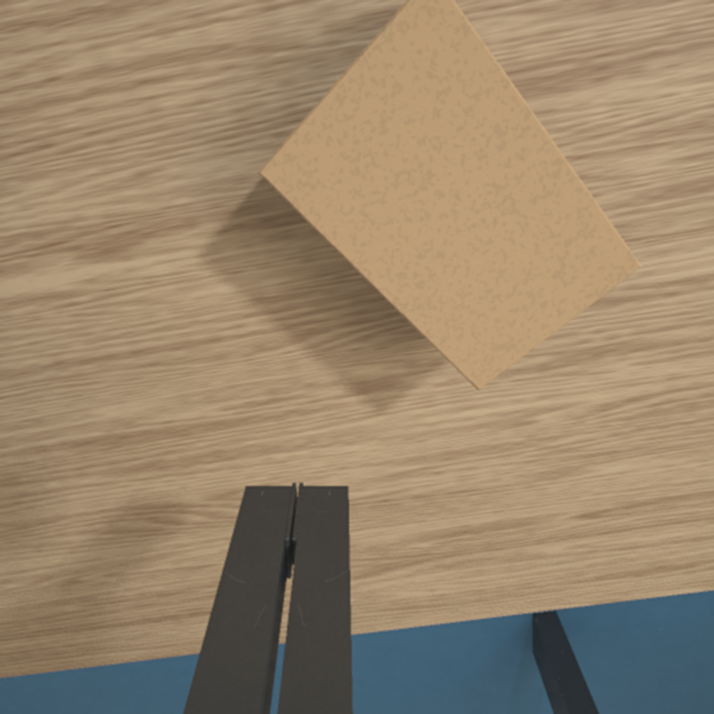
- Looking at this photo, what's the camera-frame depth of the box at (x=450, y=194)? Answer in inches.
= 6.7
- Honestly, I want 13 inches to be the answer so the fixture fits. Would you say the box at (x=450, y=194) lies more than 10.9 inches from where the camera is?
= No
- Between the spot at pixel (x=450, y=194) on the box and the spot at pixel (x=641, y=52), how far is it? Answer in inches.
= 4.6
